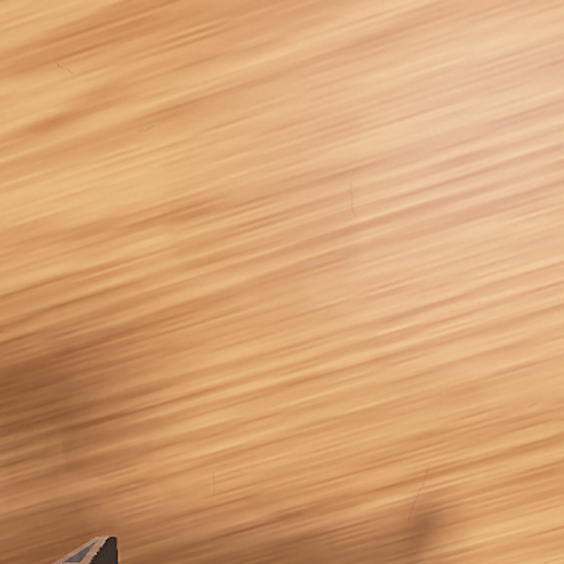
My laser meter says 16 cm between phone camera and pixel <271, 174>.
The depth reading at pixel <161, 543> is 16.7 cm.
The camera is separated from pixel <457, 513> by 16.4 cm.
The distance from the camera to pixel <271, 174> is 16 cm.
